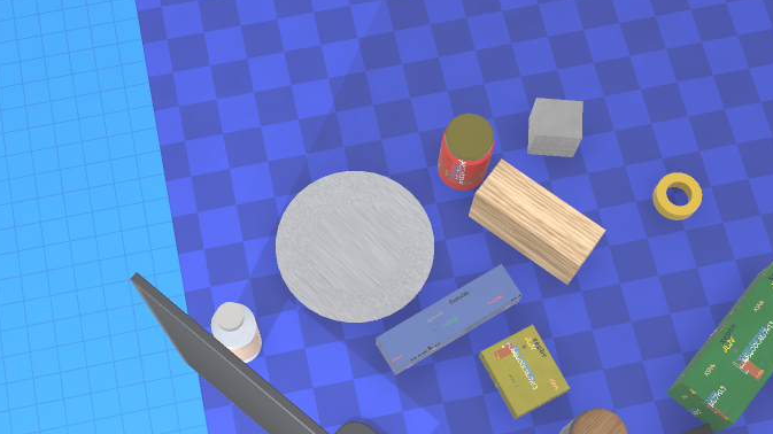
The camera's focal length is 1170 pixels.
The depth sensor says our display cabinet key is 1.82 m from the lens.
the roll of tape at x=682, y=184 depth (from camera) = 1.46 m.
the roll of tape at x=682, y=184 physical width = 0.05 m.
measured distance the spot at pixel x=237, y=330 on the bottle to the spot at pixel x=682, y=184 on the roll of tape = 0.59 m.
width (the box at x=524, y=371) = 0.07 m.
